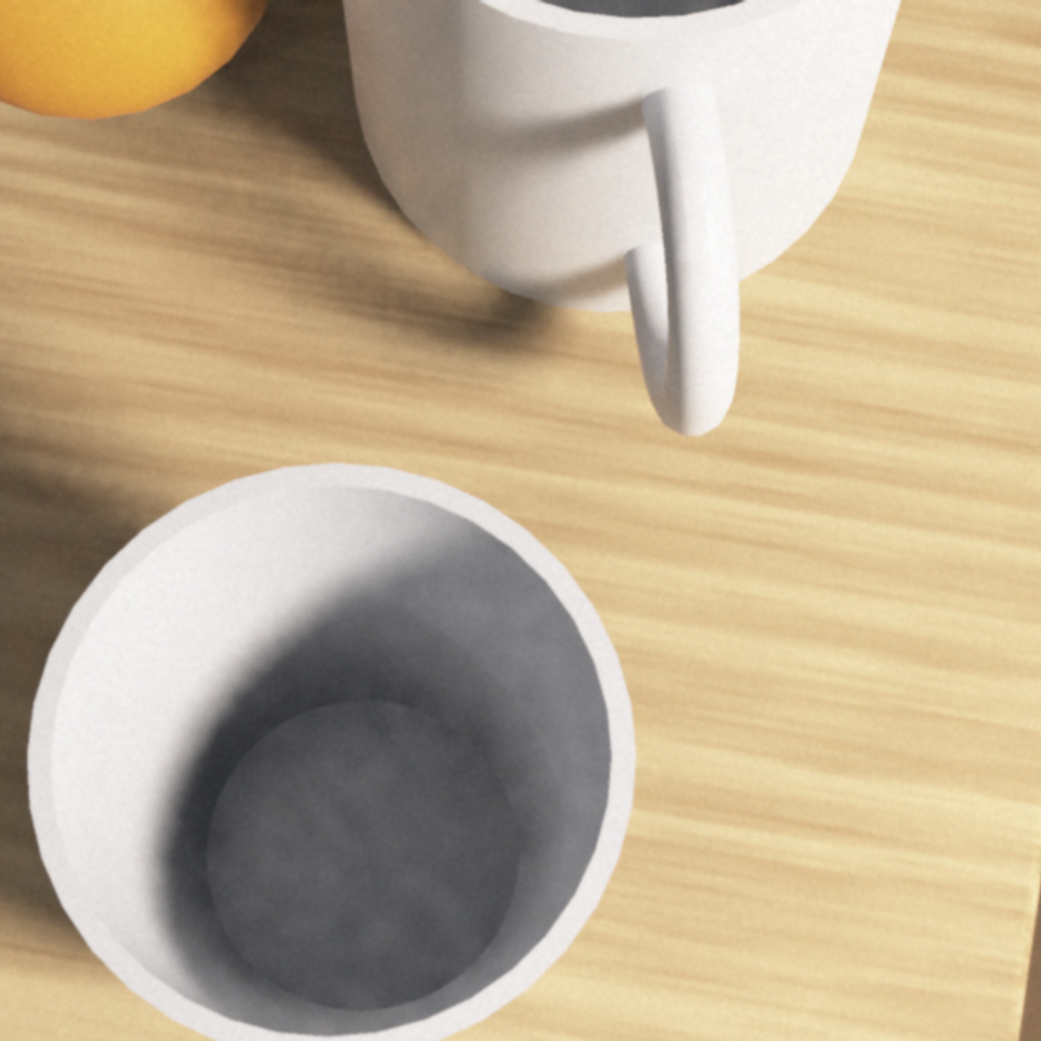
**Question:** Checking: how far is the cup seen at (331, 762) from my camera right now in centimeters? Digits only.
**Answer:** 46

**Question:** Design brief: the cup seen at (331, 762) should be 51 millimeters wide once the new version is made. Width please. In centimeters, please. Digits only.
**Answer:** 7.7

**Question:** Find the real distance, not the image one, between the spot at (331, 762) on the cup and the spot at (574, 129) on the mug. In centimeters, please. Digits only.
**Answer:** 11

